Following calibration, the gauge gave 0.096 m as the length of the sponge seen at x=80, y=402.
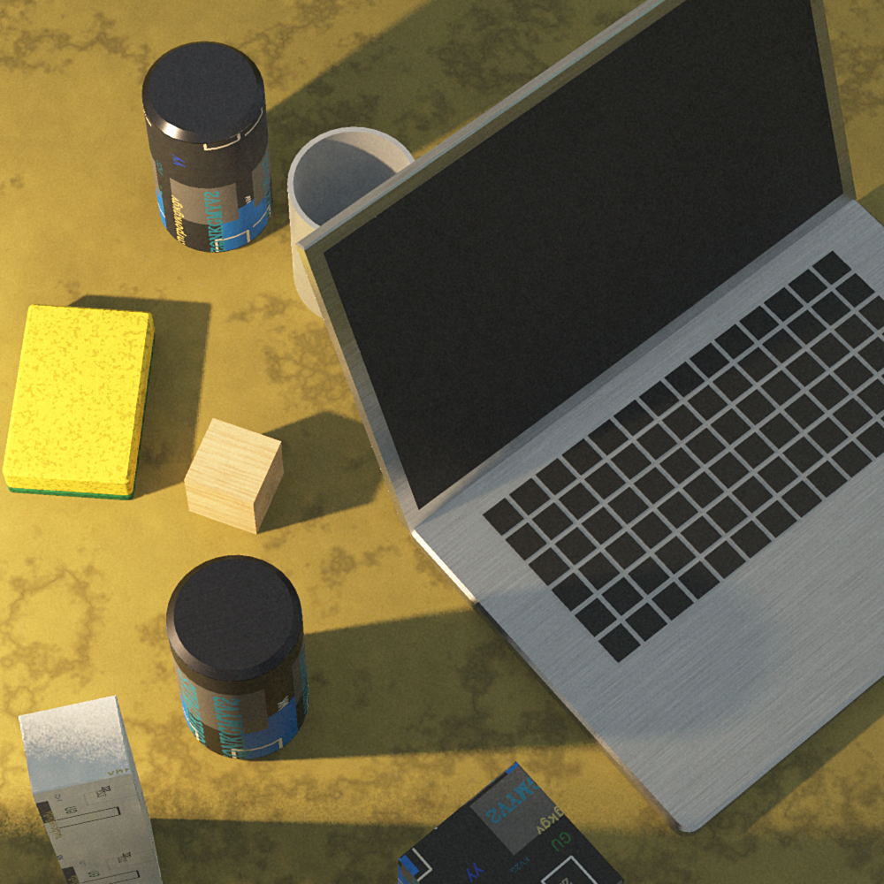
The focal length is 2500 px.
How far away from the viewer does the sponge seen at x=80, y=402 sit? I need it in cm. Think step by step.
True size ≈ 9.6 cm (as stated)
Endpoints: (66, 496), (91, 307)
Size in the image = √((91 - 66)² + (496 - 307)²) = 191 px
Depth = focal length · true size / size in the image = 2500 · 9.6 / 191 = 125.7 cm
